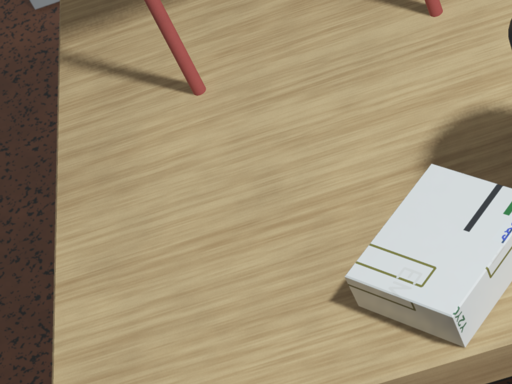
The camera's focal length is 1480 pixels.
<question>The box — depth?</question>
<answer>0.762 m</answer>
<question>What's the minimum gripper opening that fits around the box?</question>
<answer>0.074 m</answer>
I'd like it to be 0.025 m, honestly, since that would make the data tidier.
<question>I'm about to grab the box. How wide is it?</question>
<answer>0.074 m</answer>
